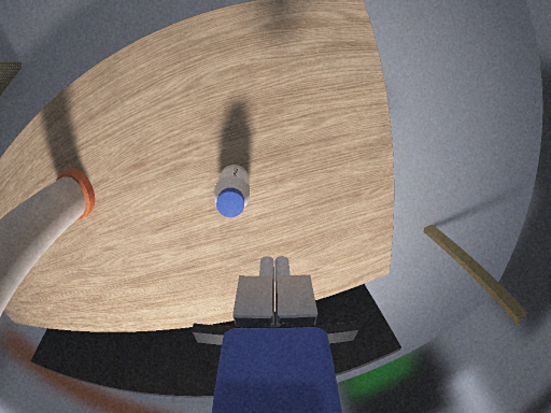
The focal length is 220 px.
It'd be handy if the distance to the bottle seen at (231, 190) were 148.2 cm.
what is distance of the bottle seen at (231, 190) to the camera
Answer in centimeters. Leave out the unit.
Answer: 22.6
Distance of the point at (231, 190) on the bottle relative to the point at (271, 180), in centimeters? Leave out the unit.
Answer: 10.2
